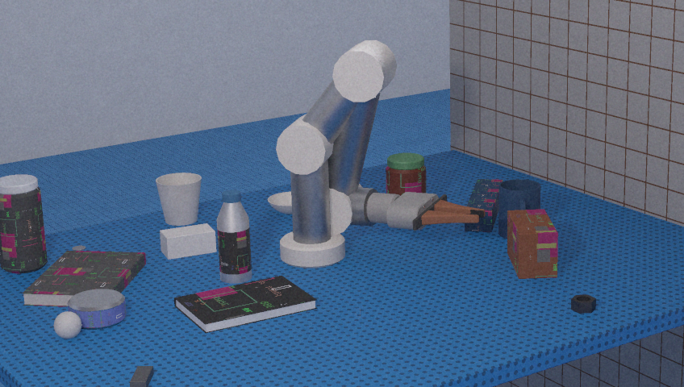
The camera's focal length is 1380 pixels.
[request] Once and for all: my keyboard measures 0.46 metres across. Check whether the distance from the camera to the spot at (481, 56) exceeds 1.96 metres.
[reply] yes
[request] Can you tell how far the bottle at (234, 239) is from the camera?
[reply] 2.18 metres
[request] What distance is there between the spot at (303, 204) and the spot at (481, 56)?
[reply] 0.71 metres
